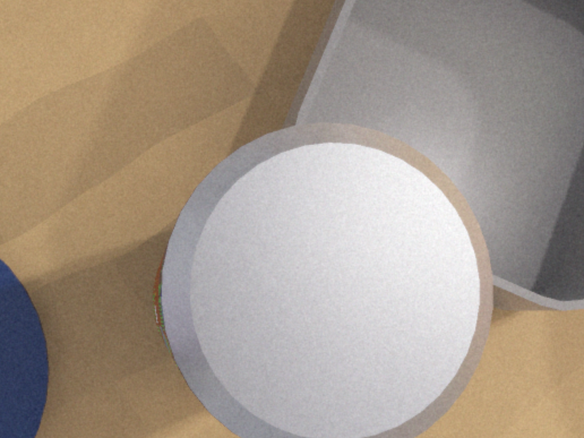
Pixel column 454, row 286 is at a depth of 13.2 cm.
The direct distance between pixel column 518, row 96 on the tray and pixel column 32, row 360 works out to 17.2 cm.
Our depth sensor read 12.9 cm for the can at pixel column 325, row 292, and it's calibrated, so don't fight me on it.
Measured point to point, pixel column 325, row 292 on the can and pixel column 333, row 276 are 0.3 cm apart.
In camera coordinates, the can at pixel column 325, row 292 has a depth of 12.9 cm.
